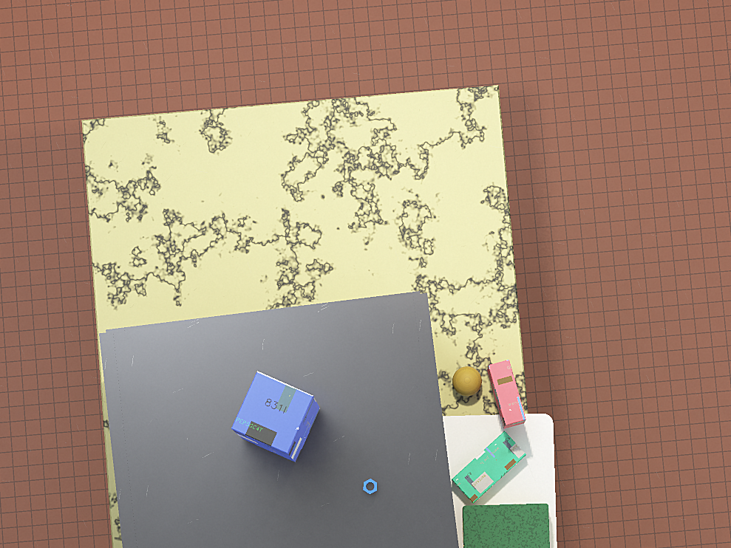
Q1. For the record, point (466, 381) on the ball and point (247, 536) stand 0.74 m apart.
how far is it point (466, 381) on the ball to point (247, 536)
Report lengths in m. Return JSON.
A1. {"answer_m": 0.74}

